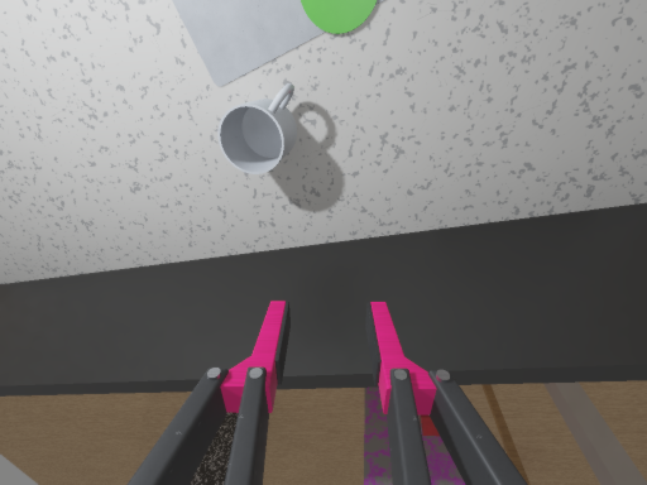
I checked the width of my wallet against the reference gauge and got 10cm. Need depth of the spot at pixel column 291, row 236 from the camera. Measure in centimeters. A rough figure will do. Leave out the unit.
55
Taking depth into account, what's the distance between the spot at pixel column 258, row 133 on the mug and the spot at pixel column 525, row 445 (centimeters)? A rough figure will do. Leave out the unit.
277
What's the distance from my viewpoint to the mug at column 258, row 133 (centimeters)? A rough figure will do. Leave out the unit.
46
